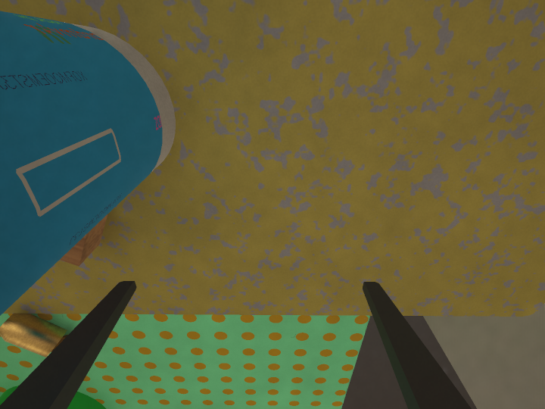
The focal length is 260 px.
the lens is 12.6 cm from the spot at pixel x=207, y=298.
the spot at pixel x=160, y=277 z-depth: 11.9 cm
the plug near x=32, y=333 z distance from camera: 12.4 cm
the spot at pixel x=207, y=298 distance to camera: 12.6 cm
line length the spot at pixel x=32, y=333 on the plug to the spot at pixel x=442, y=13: 20.5 cm
